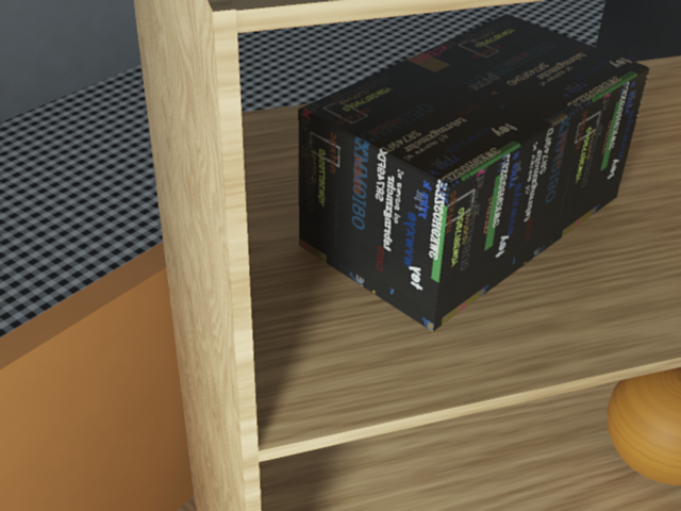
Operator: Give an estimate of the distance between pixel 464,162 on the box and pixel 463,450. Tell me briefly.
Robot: About 0.225 m, straight-line.
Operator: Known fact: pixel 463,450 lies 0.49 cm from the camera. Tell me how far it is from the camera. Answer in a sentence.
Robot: I think there's been a mix-up: it looks like 0.49 m, not 0.49 cm.
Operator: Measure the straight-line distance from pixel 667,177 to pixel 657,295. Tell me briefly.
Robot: Around 0.091 m, point to point.
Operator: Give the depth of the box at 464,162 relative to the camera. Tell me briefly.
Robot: Estimated at 0.314 m.
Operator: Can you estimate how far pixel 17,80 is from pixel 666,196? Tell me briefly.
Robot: About 2.267 m.
